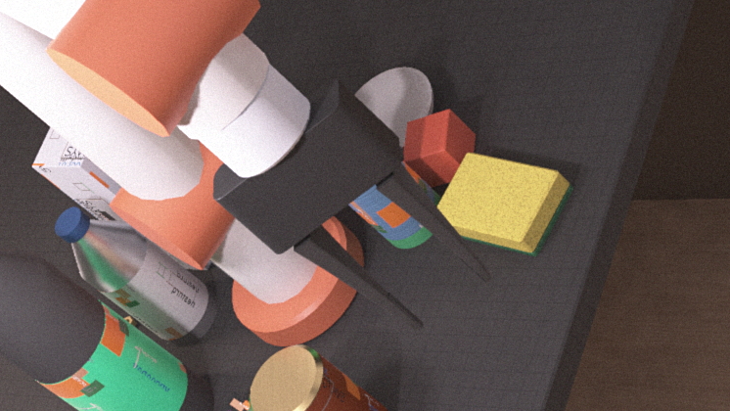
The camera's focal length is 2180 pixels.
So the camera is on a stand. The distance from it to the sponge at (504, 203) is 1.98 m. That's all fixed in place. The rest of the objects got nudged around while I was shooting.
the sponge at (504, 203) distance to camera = 1.98 m
